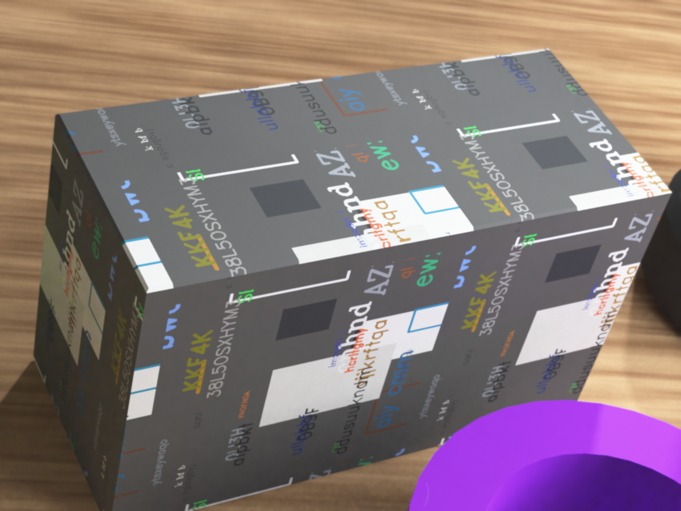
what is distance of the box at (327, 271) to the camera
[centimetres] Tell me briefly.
About 39.8 centimeters.

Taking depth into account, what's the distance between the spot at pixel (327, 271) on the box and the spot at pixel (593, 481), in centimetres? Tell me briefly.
I get 10.6 centimeters.

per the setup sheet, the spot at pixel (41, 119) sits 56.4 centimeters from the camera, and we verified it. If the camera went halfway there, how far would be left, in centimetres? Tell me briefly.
It works out to 28.2 centimeters.

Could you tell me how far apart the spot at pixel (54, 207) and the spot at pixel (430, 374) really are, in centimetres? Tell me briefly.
I get 12 centimeters.

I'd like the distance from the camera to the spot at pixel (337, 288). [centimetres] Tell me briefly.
The depth is 40.5 centimeters.

